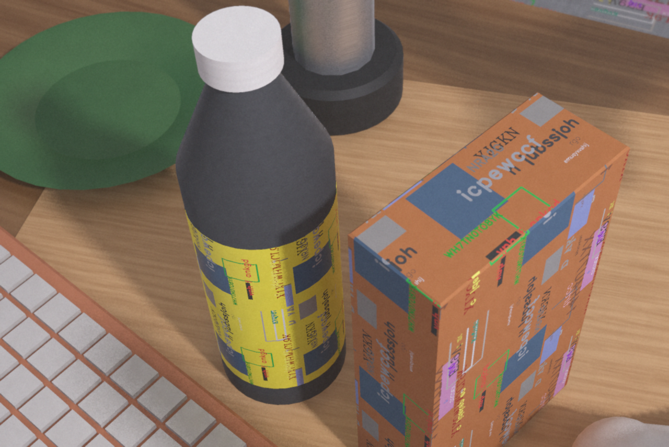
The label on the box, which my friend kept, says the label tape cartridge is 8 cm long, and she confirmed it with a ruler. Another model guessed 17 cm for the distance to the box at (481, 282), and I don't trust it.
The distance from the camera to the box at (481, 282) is 30 cm.
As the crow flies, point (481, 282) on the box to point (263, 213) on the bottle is 9 cm.
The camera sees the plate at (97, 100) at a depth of 59 cm.
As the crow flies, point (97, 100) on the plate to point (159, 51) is 5 cm.
